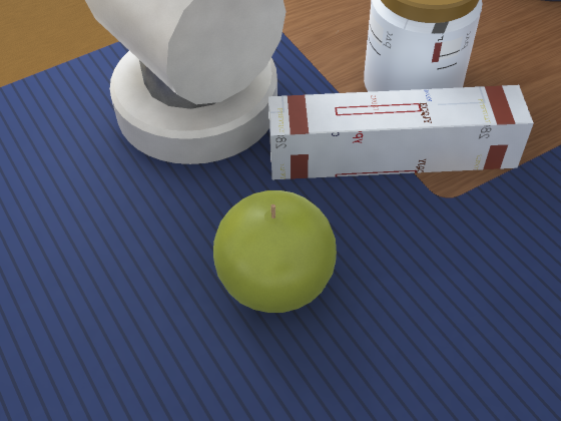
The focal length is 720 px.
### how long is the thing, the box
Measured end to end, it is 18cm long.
18cm

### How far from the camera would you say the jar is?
49.6cm

